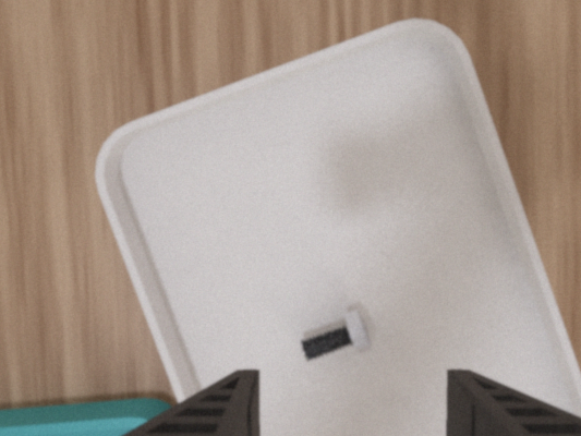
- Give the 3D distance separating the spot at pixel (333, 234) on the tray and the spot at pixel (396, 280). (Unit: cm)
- 4 centimeters
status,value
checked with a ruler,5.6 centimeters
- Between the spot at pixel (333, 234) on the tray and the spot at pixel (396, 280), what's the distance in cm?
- 5.6 centimeters
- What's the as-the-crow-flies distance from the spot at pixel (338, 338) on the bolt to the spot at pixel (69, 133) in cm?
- 24.3 centimeters
